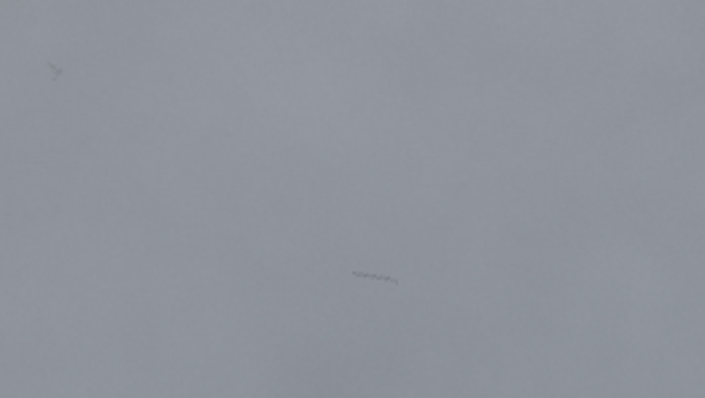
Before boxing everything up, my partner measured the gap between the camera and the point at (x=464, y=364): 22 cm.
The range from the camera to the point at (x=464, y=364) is 22 cm.
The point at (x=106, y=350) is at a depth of 23.1 cm.
